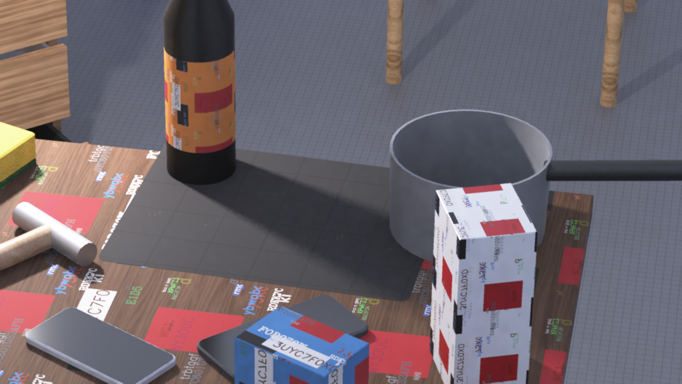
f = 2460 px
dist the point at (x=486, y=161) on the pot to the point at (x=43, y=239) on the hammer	0.49 meters
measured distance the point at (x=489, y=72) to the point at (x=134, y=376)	2.12 meters
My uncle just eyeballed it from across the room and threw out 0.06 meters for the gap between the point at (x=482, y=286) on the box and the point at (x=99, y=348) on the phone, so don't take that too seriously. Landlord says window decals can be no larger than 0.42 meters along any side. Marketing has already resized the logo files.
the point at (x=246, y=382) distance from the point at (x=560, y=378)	0.37 meters
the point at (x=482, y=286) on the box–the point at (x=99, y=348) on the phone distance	0.39 meters
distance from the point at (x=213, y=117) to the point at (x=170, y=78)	0.06 meters
